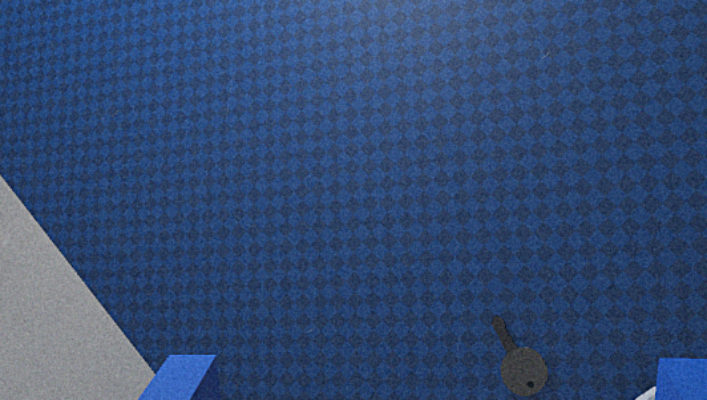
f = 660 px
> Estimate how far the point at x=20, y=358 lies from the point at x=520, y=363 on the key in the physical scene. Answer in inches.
48 inches.
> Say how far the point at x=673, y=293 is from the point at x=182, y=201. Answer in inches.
12.8 inches.
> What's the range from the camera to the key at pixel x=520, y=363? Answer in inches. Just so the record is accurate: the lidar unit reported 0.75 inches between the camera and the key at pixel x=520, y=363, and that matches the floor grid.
I think there's been a mix-up: it looks like 14.6 inches, not 0.75 inches.
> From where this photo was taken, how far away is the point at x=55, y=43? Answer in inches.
21.4 inches.
